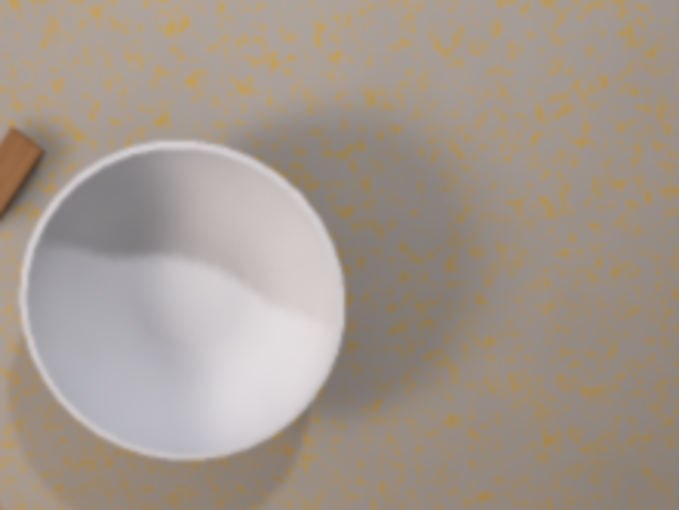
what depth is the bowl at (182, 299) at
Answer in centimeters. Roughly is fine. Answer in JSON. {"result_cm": 33}
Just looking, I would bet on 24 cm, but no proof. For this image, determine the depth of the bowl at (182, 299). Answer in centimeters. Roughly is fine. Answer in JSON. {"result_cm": 33}
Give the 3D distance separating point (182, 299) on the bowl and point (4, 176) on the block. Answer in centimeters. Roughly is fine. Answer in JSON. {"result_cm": 11}
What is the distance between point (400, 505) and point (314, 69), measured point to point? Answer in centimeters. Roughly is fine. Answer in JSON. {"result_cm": 25}
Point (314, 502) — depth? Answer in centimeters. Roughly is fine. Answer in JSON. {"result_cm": 36}
